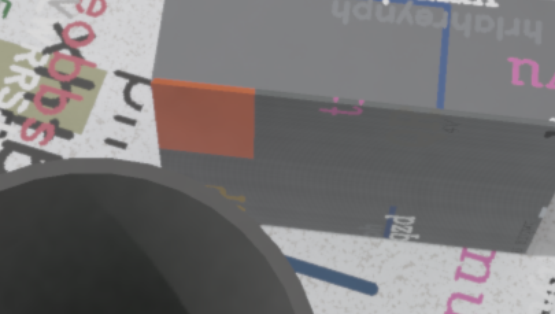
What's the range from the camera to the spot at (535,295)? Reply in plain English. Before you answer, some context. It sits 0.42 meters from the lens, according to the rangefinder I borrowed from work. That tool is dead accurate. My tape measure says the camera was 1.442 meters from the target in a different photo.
The spot at (535,295) has a depth from the camera of 0.42 meters.
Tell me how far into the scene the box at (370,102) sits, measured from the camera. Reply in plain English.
The distance between the lens and the box at (370,102) is 0.35 meters.
